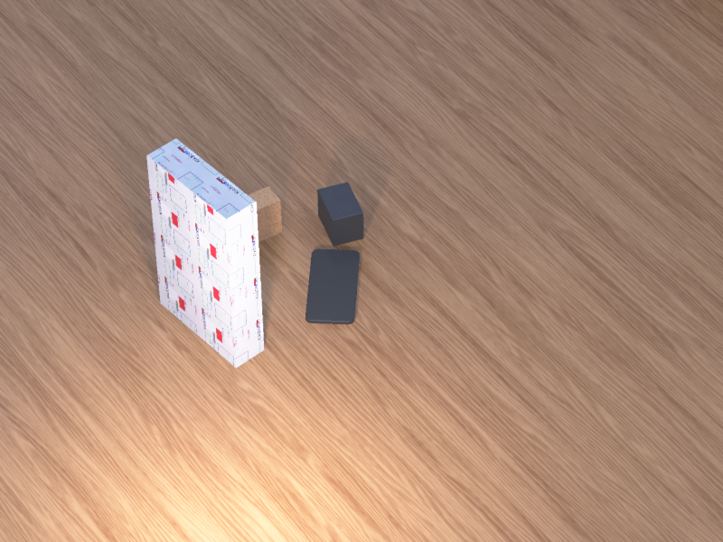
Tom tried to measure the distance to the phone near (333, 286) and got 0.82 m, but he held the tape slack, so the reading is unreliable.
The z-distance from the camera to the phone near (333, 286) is 4.1 m.
